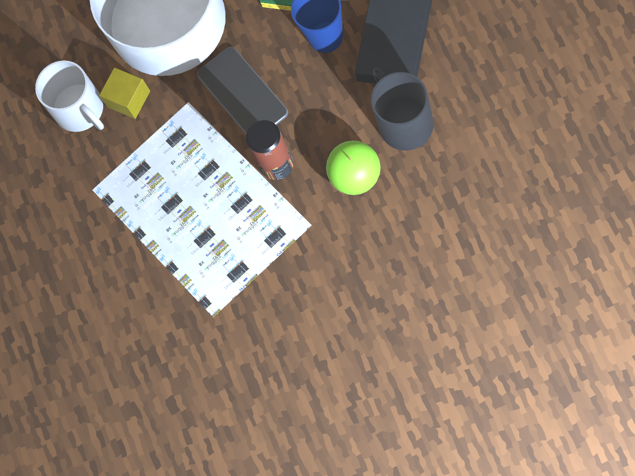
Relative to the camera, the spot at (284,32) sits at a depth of 9.1 feet.
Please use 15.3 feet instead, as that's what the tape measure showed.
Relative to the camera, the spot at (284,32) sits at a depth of 15.3 feet.
